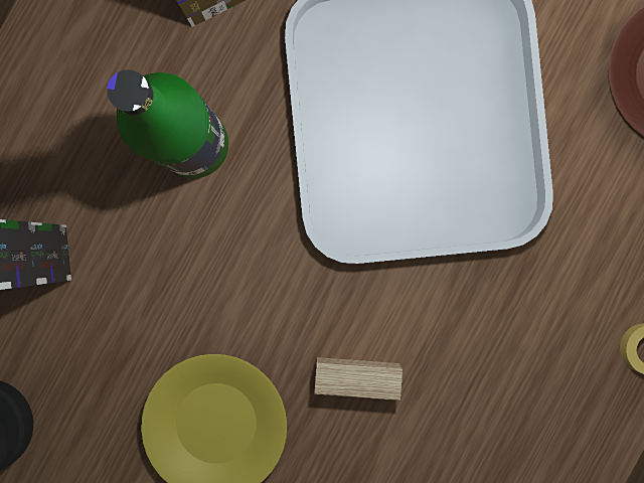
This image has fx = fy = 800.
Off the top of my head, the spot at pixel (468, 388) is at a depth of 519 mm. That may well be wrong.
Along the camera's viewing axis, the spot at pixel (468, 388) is 880 mm out.
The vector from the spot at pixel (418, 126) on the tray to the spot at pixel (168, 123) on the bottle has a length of 323 mm.
